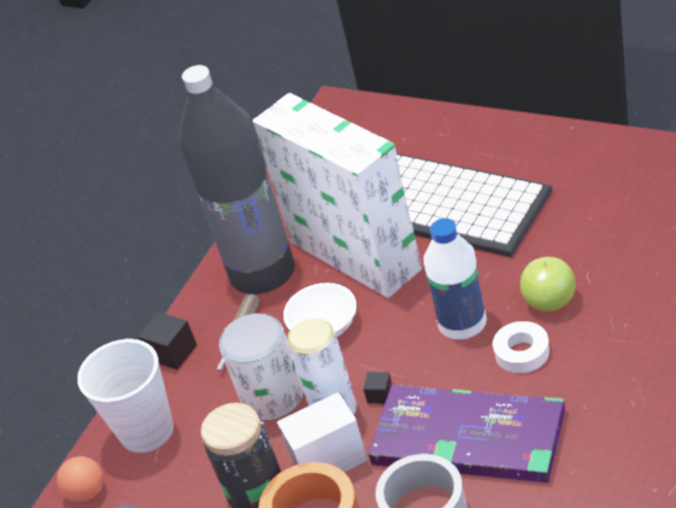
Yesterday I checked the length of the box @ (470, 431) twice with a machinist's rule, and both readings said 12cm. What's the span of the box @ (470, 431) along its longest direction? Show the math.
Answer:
True size = 12.0 cm (as stated)
No estimate is needed, so the answer is 12.0 cm.
